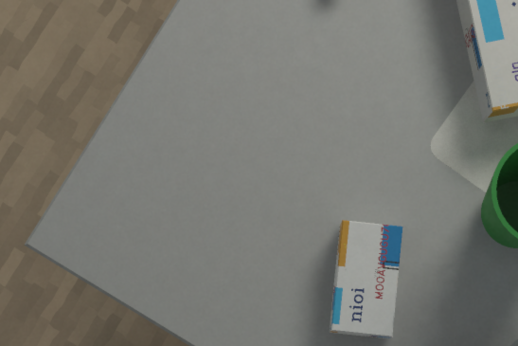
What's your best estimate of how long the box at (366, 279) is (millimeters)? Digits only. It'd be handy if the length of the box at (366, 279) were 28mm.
74
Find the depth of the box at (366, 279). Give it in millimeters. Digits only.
864
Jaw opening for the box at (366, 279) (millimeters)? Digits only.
41
